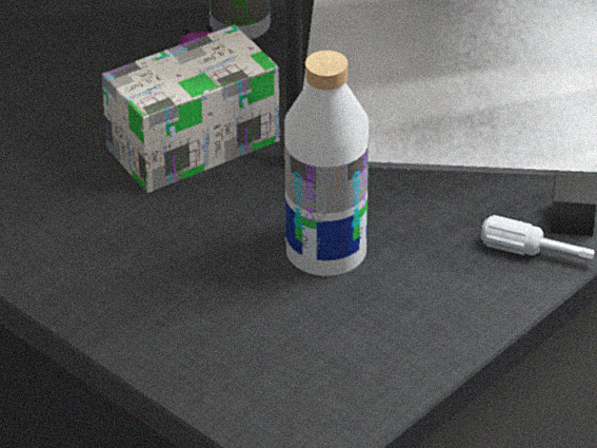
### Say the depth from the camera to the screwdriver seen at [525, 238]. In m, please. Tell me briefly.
1.83 m.

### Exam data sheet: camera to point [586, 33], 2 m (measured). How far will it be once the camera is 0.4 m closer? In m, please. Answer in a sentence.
That would be 1.6 m.

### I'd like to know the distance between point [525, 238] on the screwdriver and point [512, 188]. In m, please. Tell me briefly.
0.08 m

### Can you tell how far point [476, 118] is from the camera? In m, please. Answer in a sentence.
It's 1.91 m away.

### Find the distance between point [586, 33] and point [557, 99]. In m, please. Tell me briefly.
0.09 m

